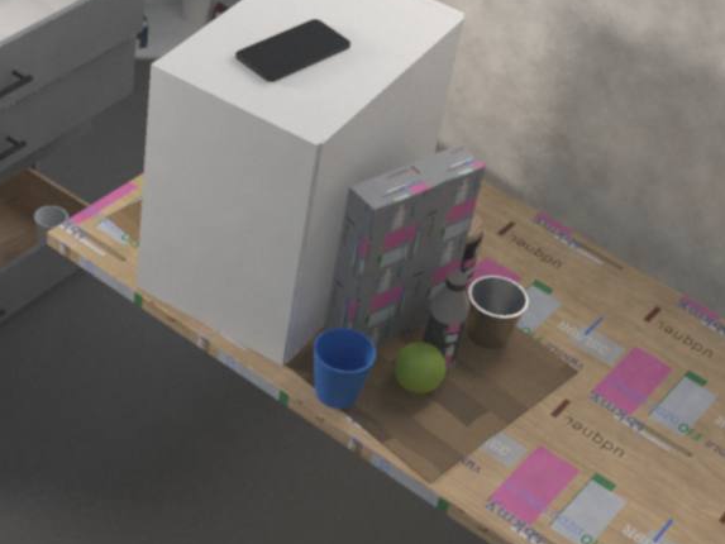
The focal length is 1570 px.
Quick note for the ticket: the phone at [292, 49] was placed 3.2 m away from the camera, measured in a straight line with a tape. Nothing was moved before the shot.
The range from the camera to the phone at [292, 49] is 3.2 m.
